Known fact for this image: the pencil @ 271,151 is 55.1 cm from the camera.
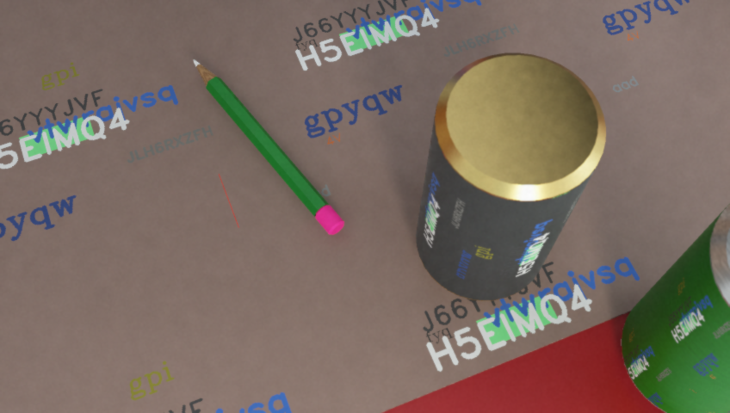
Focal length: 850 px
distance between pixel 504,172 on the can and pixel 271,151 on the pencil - 20.6 cm.
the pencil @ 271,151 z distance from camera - 55.1 cm.
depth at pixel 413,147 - 56.7 cm.
